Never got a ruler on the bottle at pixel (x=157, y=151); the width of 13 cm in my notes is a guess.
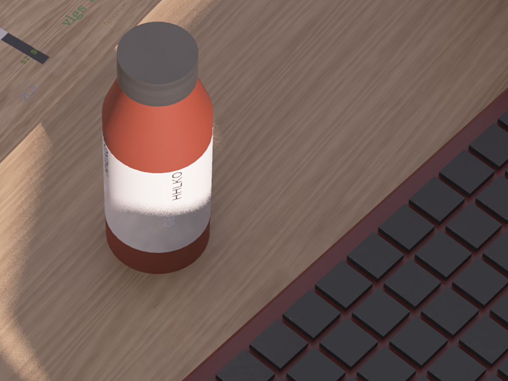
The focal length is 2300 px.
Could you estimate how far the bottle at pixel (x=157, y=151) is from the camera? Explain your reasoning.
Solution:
True span ≈ 4.1 cm
Opposite edges: (102, 147), (212, 147)
Span in pixels = 212 − 102 = 110 px
Distance from the camera = focal length × true span / span in pixels = 2300 × 4.1 / 110 = 85.7 cm
